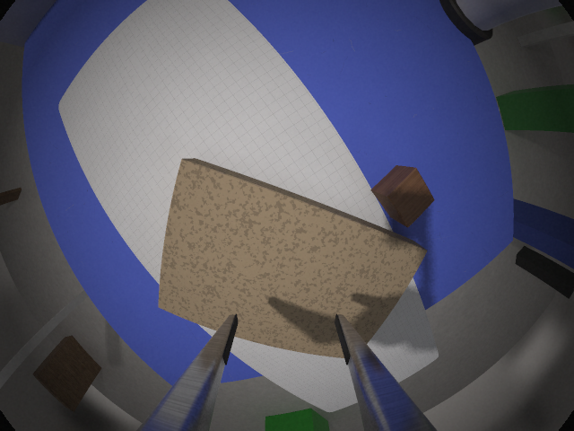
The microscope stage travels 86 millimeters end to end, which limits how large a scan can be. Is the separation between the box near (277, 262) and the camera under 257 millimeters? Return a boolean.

True

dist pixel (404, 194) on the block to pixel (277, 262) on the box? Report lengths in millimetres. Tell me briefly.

Looks like 115 millimeters.

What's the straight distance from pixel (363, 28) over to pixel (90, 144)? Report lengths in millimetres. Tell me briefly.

approx 314 millimeters

